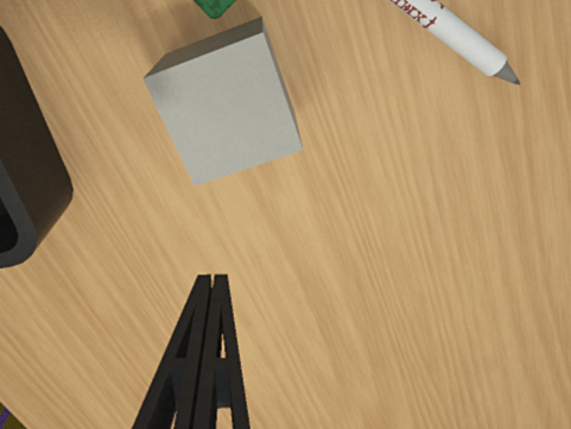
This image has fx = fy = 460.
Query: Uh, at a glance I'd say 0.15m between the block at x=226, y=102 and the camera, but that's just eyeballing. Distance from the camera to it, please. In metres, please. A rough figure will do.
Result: 0.17m
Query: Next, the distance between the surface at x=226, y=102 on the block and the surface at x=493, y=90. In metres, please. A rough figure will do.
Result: 0.13m
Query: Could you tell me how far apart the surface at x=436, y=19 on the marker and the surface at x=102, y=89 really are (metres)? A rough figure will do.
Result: 0.15m
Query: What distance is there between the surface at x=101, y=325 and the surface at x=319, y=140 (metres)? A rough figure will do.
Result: 0.18m
